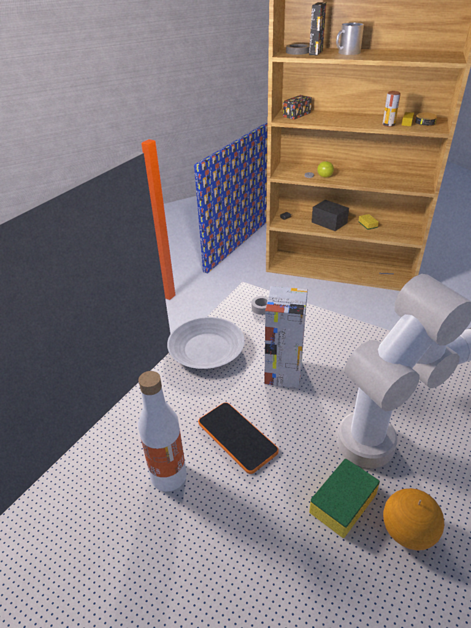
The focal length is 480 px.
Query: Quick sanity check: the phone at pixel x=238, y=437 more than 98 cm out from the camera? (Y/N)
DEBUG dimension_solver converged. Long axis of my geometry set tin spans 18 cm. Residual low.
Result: N
